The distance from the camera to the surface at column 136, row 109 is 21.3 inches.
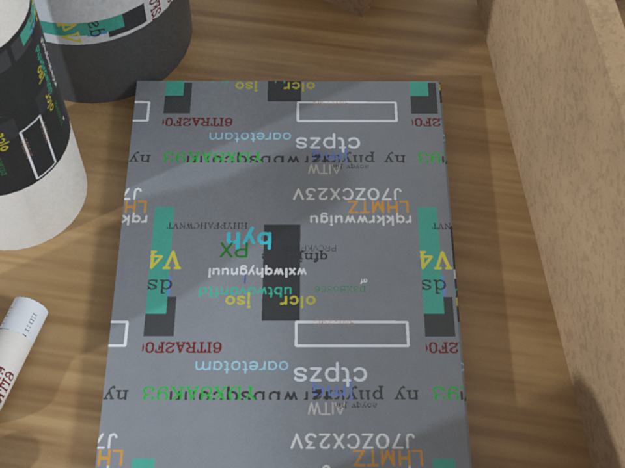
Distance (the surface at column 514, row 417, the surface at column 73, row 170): 9 inches
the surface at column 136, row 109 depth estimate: 21.3 inches
